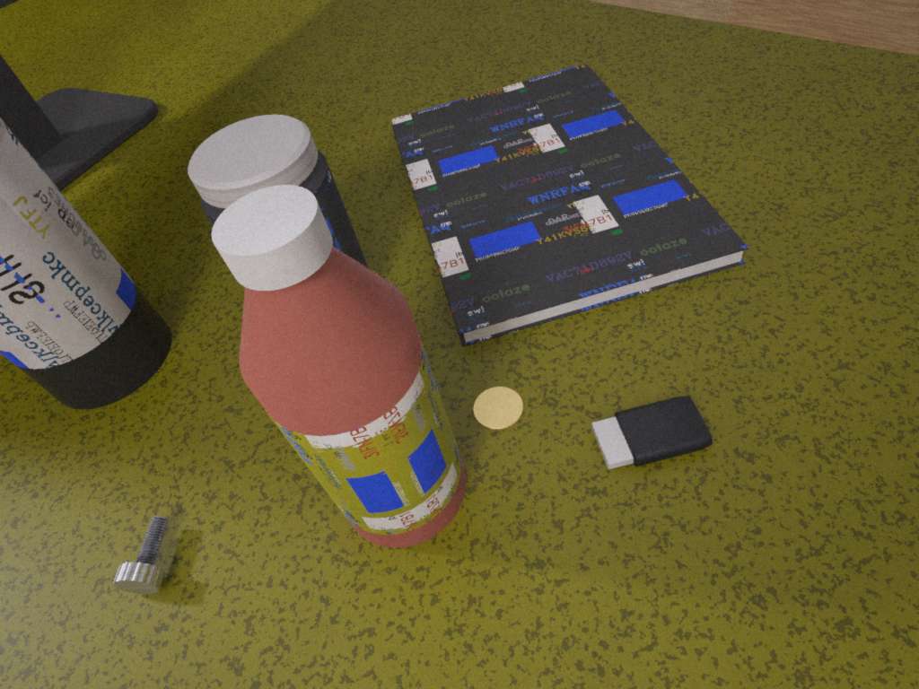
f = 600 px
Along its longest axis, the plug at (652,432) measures 4.8 centimetres.
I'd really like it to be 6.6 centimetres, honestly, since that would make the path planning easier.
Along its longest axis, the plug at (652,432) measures 4.8 centimetres.
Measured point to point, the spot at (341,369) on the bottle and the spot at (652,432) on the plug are 15.7 centimetres apart.
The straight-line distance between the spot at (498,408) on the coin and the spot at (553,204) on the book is 15 centimetres.
